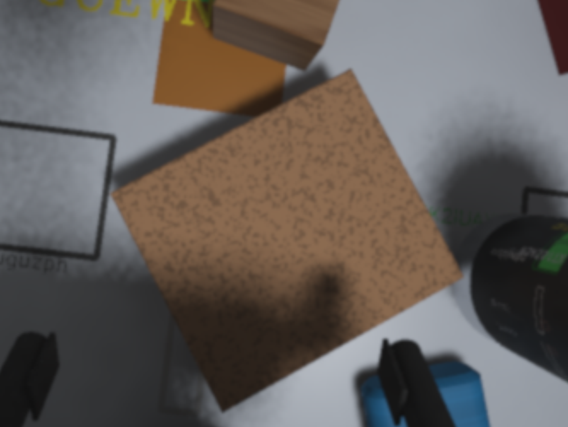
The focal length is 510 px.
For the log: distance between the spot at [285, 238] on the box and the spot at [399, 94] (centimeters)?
It's about 8.3 cm.
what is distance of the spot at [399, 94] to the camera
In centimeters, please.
It's roughly 21.6 cm from the lens.
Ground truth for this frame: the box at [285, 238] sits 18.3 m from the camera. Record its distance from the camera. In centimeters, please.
I think there's been a mix-up: it looks like 18.3 cm, not 18.3 m.
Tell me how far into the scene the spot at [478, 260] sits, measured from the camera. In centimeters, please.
Approximately 20.5 cm.
